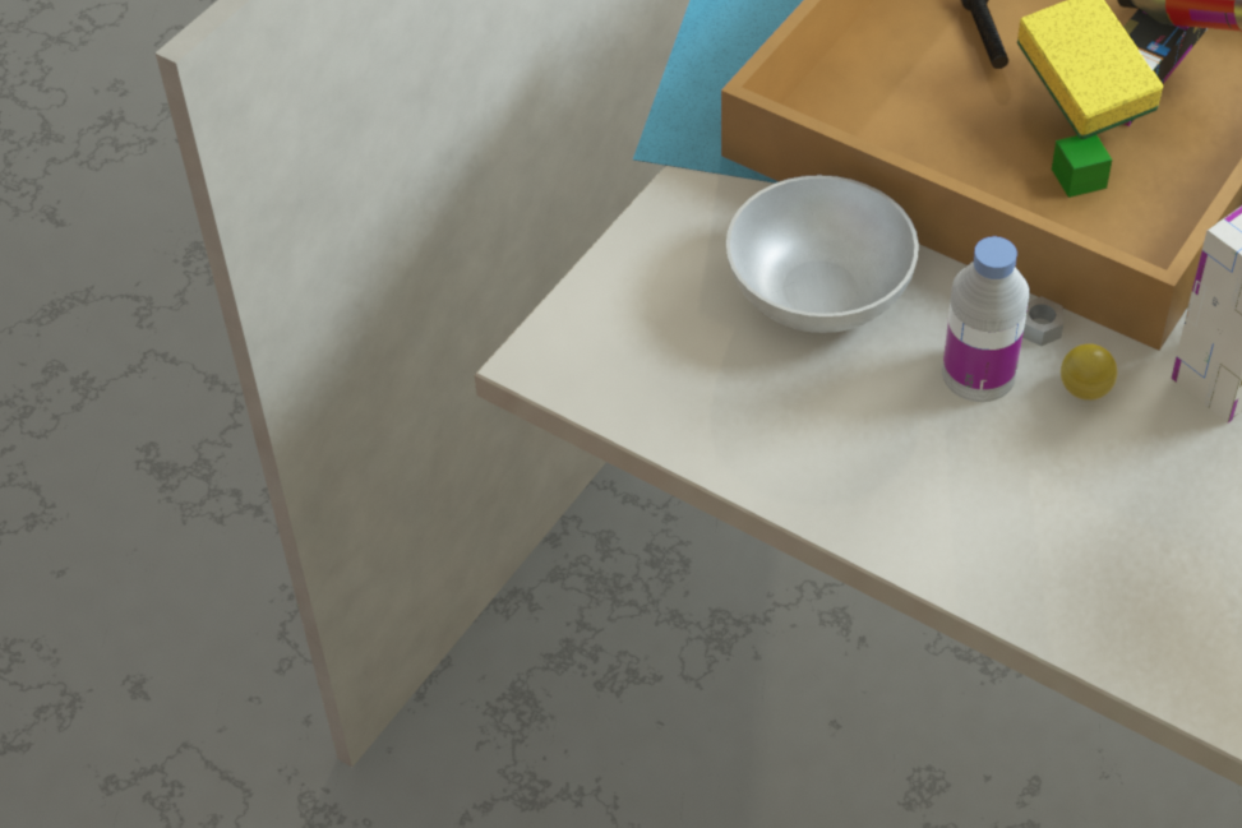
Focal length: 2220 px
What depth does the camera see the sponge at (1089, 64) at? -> 1.81 meters
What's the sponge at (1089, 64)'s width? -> 0.08 meters
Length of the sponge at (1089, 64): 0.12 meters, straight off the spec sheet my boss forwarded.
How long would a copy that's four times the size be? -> 0.48 meters
